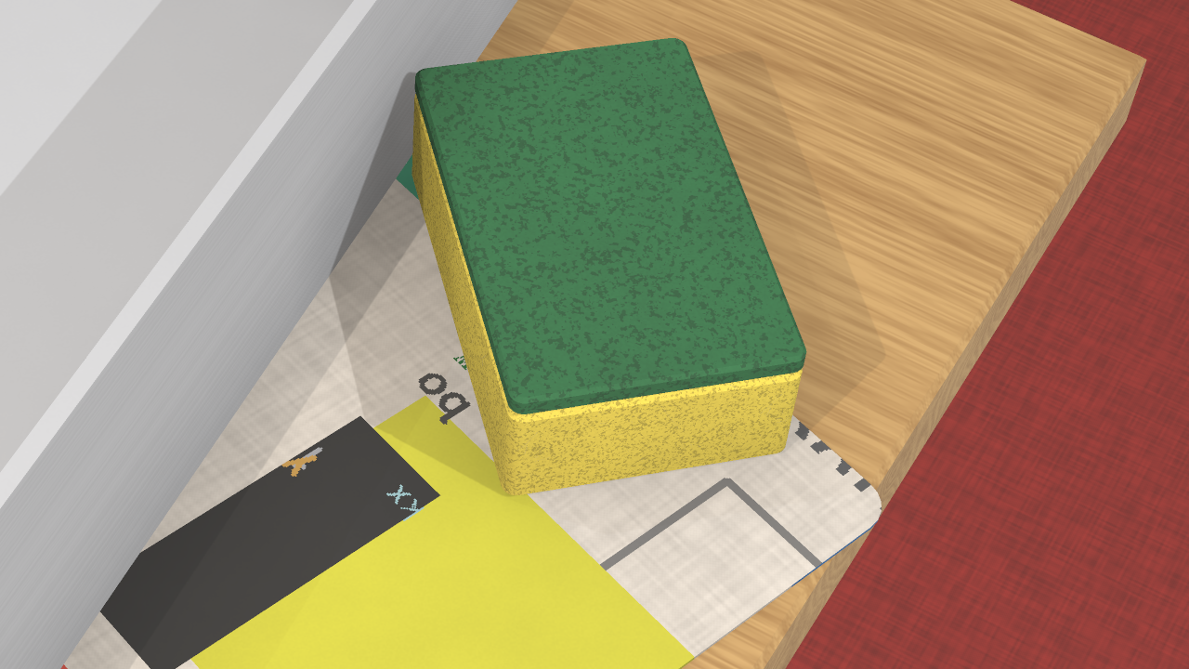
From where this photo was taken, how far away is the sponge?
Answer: ~24 inches.
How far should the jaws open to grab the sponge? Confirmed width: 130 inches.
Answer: 130 inches can't be right. It looks like about 3 inches.
